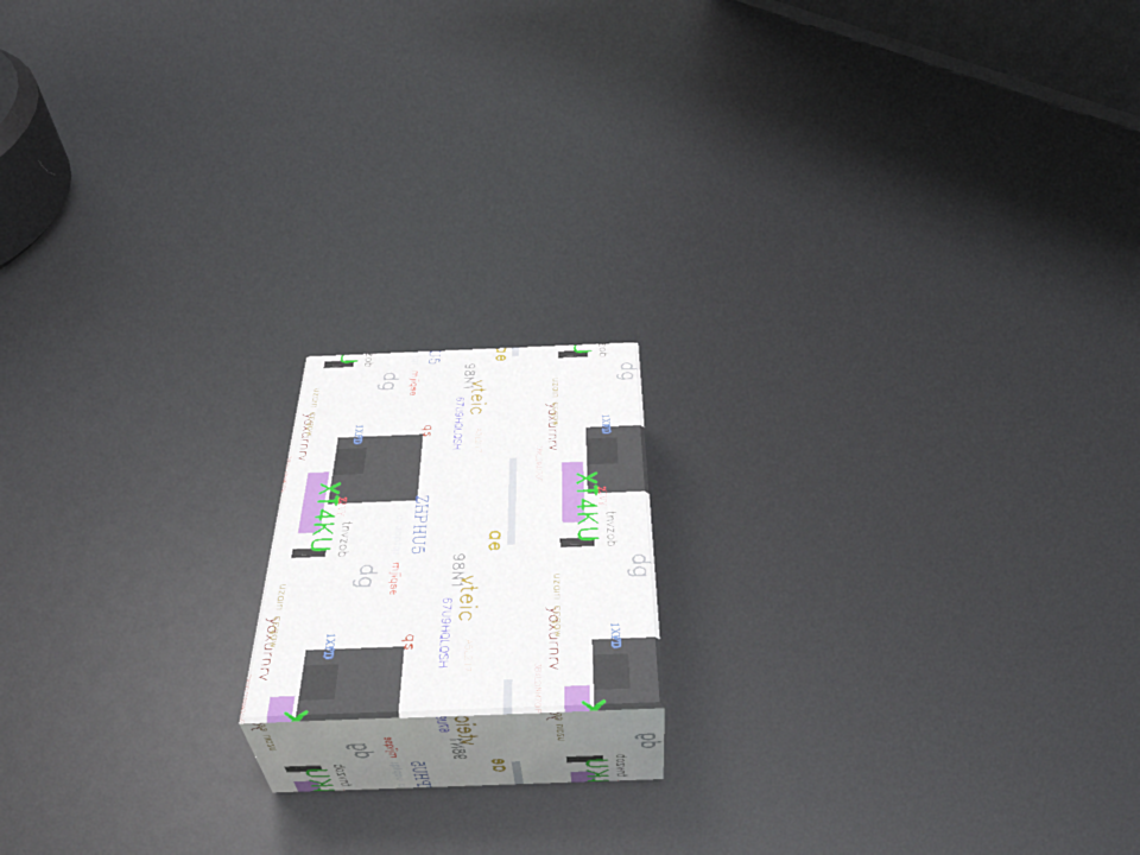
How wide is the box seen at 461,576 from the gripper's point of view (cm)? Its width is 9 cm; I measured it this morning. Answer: 9
